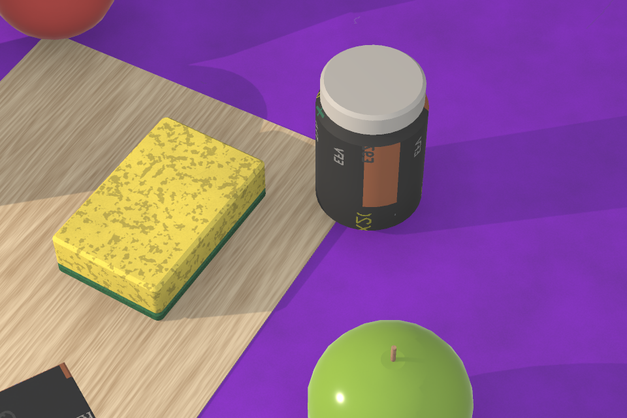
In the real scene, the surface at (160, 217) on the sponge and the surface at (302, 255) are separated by 8.4 centimeters, point to point.
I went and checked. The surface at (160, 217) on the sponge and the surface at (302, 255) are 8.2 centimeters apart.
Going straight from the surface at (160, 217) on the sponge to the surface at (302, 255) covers 8.2 centimeters.
